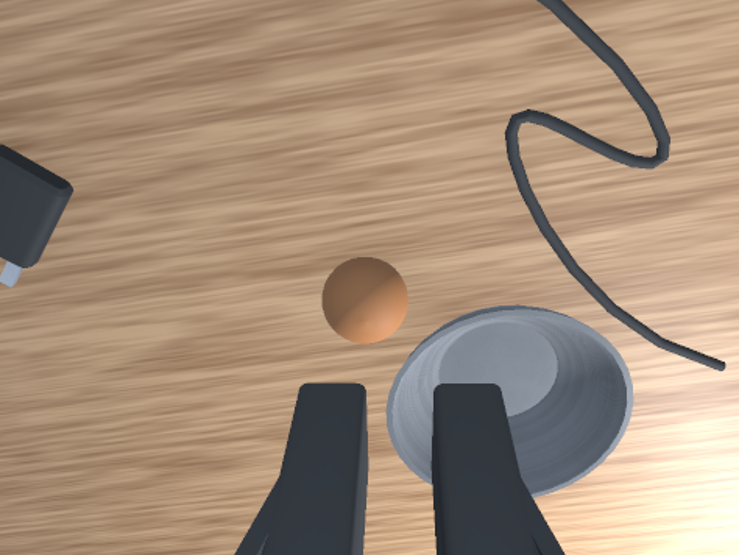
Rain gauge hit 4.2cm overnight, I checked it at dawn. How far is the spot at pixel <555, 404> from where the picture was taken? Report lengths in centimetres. 32.7cm
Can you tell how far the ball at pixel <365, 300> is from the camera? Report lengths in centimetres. 26.5cm
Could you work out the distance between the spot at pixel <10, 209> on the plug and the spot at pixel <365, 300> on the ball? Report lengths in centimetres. 16cm
